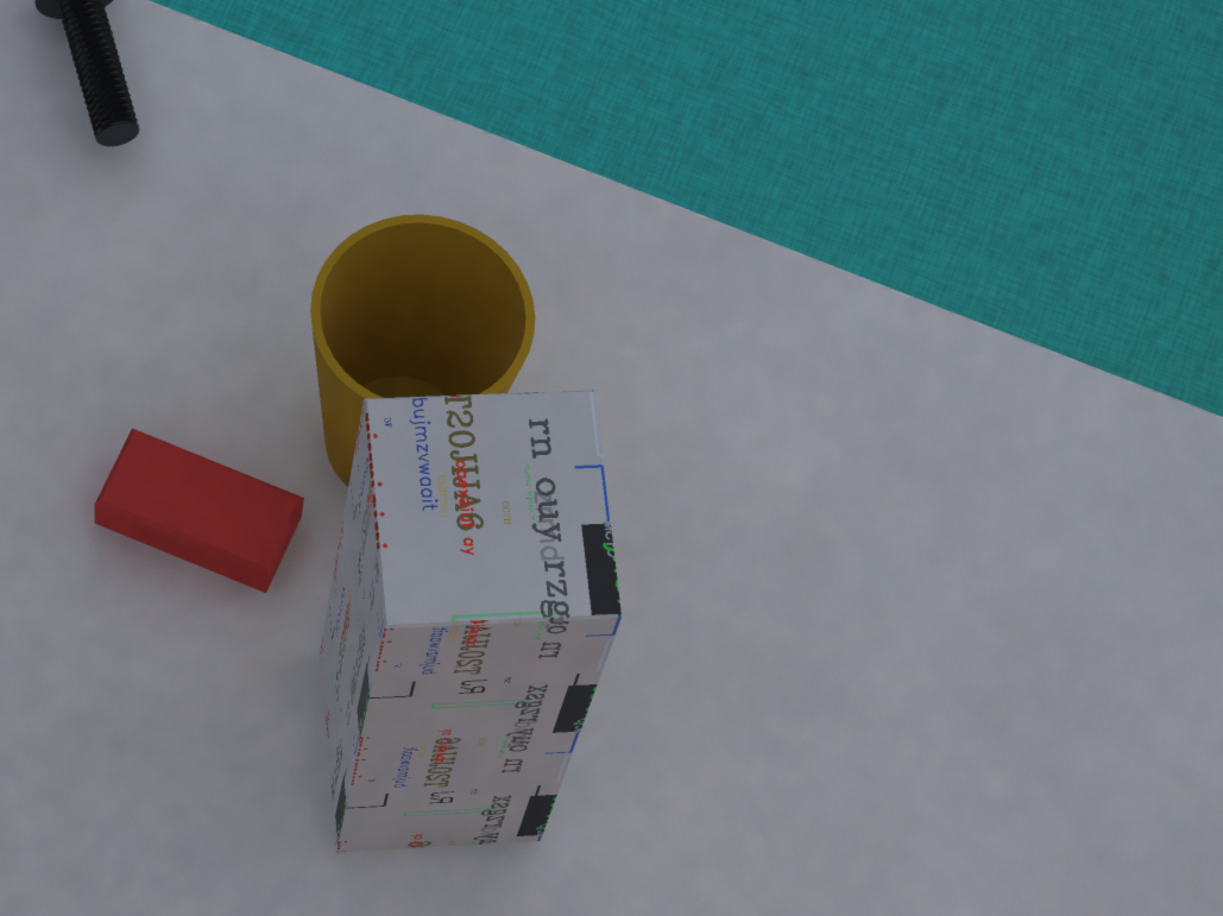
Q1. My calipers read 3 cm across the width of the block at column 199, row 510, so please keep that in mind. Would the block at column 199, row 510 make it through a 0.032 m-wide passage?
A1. yes

